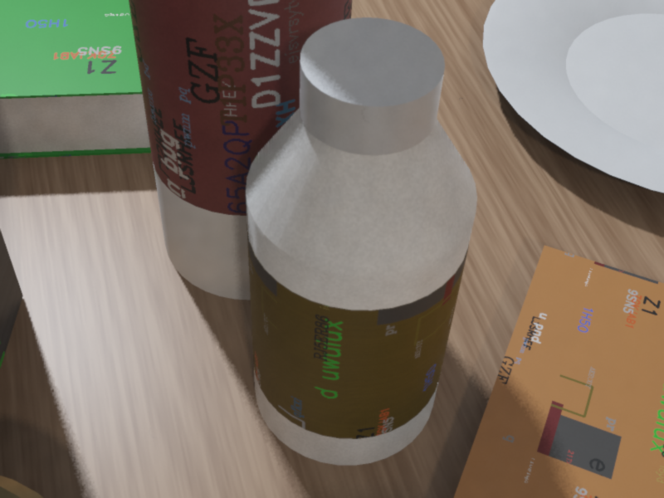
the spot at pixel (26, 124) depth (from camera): 33 cm.
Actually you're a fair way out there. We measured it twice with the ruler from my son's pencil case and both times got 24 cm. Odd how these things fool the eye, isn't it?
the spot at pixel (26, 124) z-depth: 24 cm.
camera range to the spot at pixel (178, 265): 22 cm.
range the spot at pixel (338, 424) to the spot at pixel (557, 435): 4 cm.
